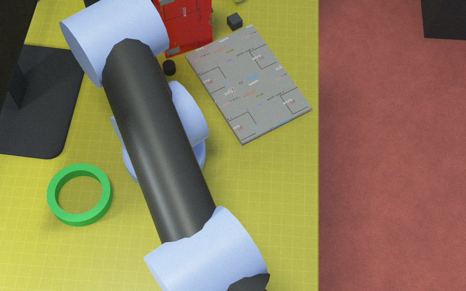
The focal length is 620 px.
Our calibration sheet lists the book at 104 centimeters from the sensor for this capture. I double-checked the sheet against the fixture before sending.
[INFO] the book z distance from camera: 104 centimeters.
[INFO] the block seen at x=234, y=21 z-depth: 108 centimeters.
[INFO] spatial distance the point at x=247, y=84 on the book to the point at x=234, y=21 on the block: 12 centimeters.
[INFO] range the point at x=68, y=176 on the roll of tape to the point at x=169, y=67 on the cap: 25 centimeters.
